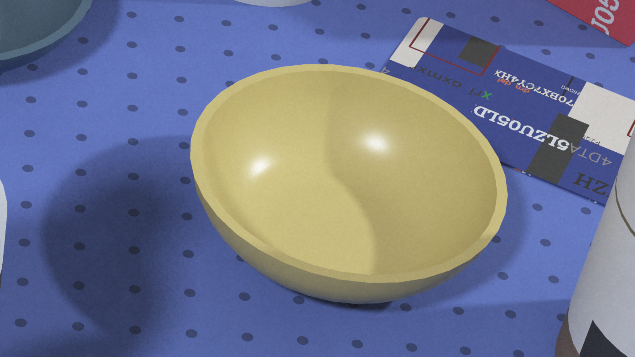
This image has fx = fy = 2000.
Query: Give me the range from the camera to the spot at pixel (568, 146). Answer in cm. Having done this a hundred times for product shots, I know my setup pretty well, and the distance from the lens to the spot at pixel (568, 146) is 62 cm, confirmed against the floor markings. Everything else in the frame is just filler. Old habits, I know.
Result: 62 centimetres
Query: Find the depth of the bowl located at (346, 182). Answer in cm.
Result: 58.5 centimetres
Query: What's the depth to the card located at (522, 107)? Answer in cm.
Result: 63 centimetres
